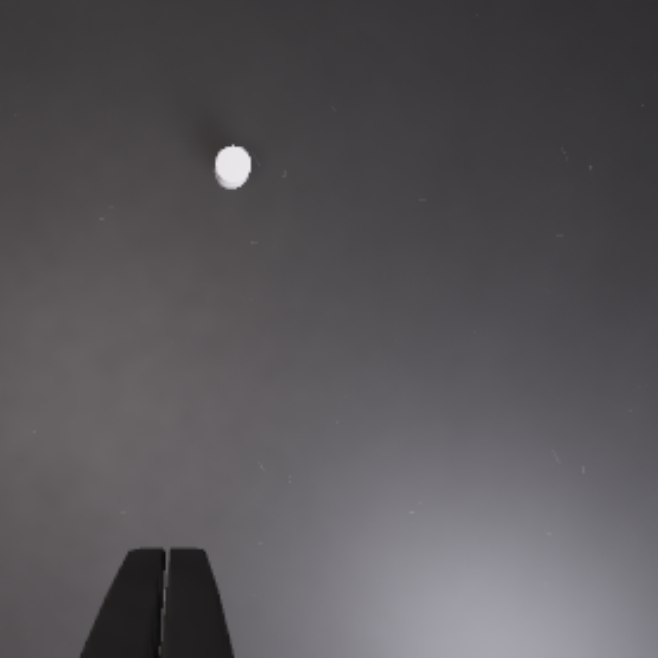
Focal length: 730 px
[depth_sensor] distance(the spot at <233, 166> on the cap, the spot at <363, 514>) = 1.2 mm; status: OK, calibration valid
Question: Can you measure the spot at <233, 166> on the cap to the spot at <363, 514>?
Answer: I think there's been a mix-up: it looks like 218 mm, not 1.2 mm.

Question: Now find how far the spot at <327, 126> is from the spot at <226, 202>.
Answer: 72 mm

